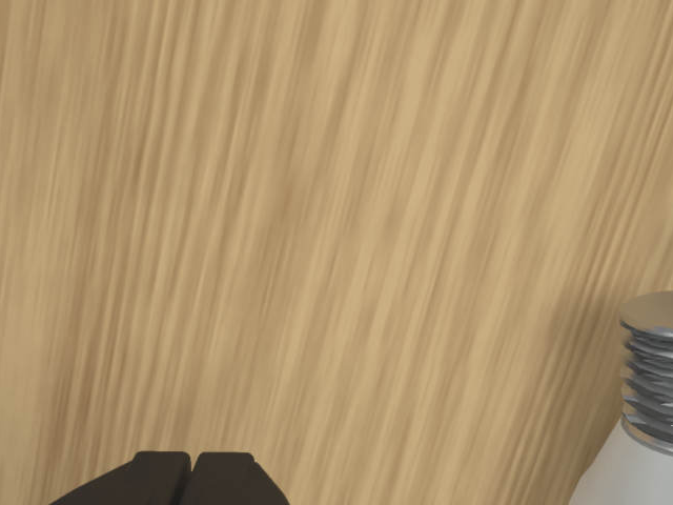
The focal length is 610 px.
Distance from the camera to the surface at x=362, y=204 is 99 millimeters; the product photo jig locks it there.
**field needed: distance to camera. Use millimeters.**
99 millimeters

